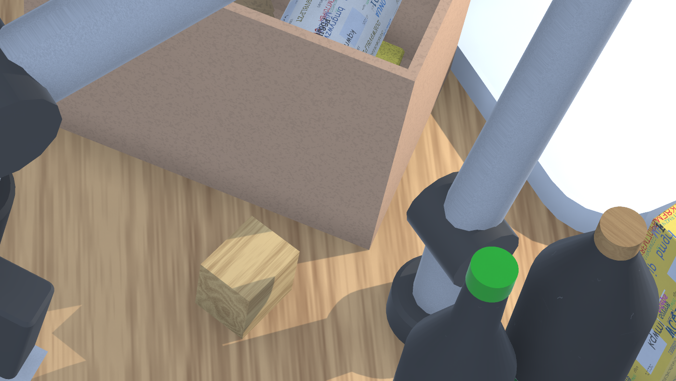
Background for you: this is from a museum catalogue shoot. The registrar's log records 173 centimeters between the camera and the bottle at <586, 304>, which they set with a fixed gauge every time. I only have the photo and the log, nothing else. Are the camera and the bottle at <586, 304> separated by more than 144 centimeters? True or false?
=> true
